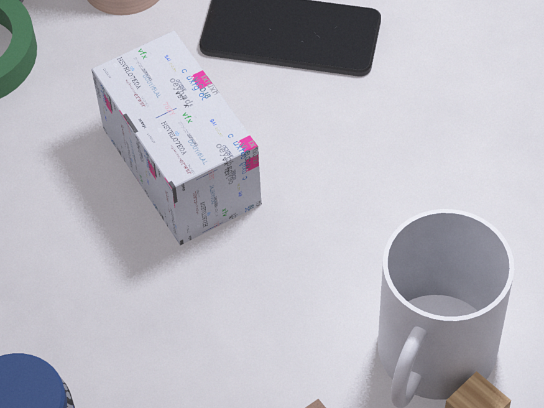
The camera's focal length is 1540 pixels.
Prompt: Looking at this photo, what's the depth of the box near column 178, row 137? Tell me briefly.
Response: Looks like 1114 millimeters.

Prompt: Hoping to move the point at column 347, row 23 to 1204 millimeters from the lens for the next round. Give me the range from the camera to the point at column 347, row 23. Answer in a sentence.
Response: It's about 1258 millimeters away.

